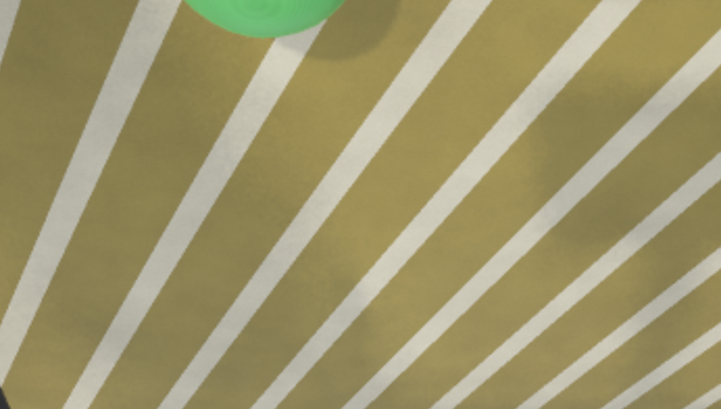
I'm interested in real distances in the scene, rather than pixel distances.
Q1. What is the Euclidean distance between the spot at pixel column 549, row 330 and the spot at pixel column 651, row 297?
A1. 4.2 centimetres or so.

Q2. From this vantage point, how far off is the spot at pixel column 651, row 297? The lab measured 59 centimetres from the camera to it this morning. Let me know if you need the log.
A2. 59 centimetres, going by the figure you gave.

